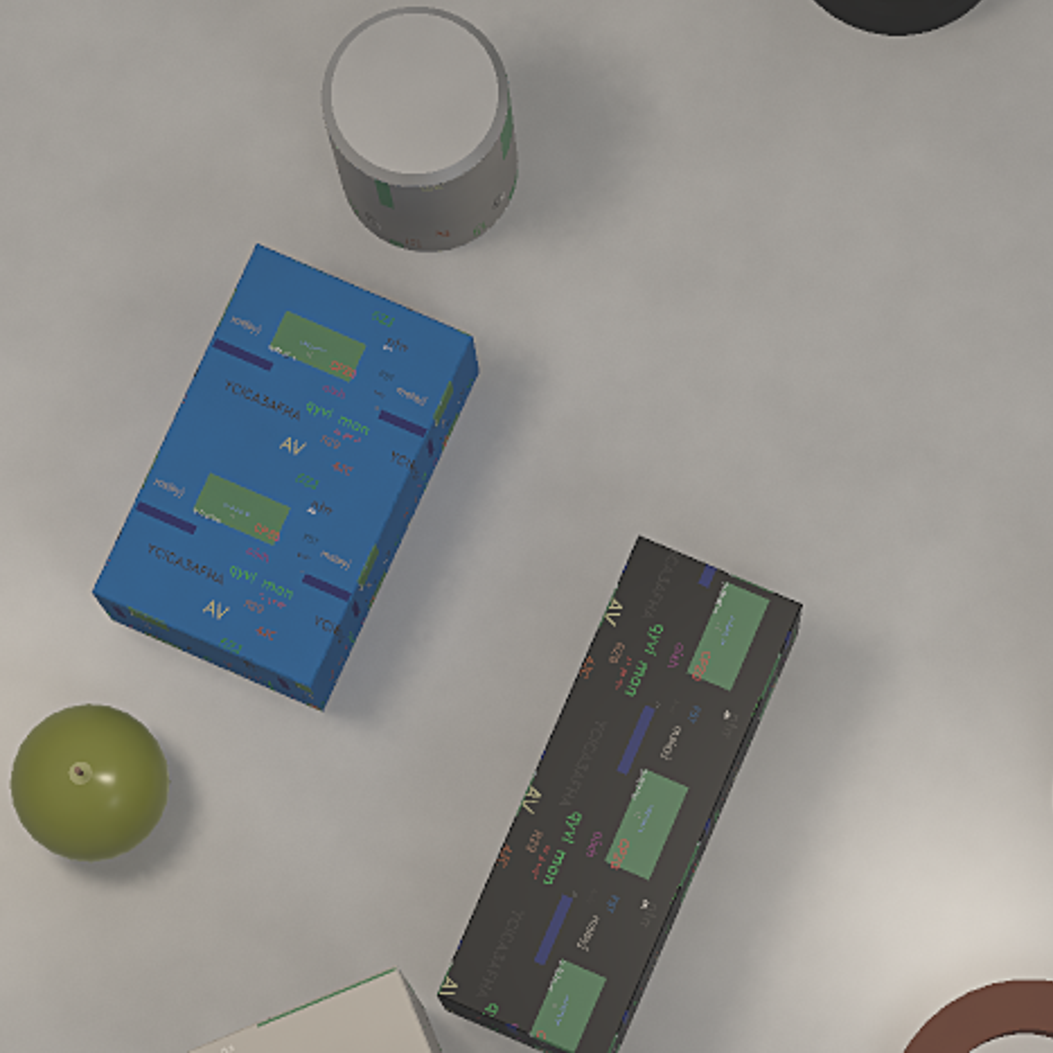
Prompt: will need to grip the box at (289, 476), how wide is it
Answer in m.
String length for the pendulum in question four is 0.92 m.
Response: 0.1

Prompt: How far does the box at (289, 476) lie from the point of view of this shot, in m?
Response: 1.74

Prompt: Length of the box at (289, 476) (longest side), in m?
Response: 0.16

